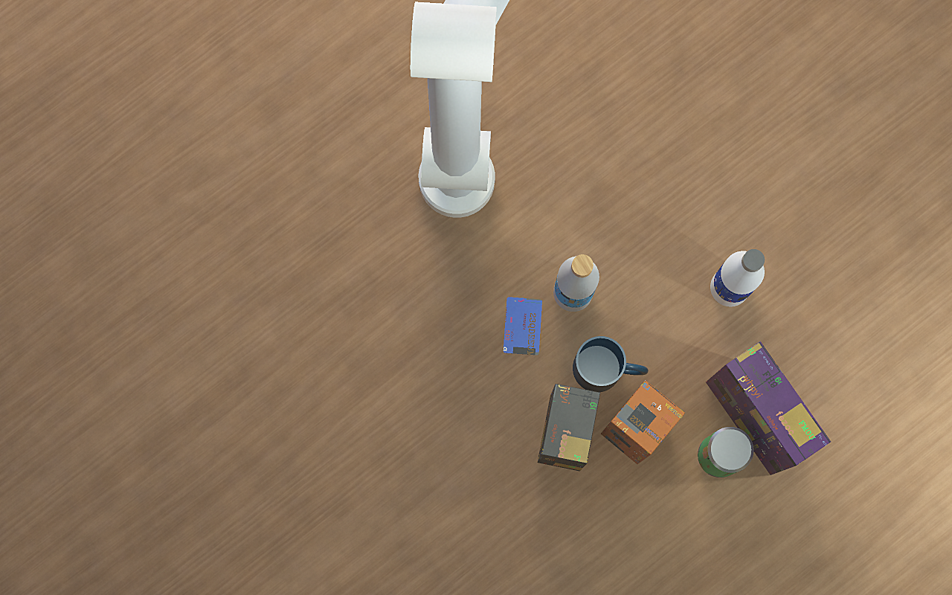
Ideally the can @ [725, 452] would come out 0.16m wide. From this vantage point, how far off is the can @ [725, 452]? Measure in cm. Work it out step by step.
True size ≈ 6.4 cm
Edges: (715, 432), (735, 472)
Size in the image = √((735 − 715)² + (472 − 432)²) = 45 px
Focal length ≈ 1760 px
Distance = focal length × true size / size in the image = 1760 × 6.4 / 45 = 250.3 cm
